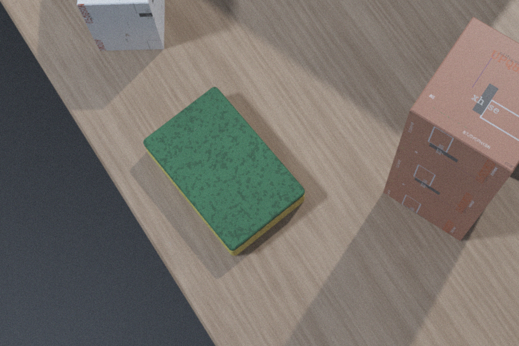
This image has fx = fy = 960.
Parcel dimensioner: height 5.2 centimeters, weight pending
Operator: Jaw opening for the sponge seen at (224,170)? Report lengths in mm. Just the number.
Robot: 75
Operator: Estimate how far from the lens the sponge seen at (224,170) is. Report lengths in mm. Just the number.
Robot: 740
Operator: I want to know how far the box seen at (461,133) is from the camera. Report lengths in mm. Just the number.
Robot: 569
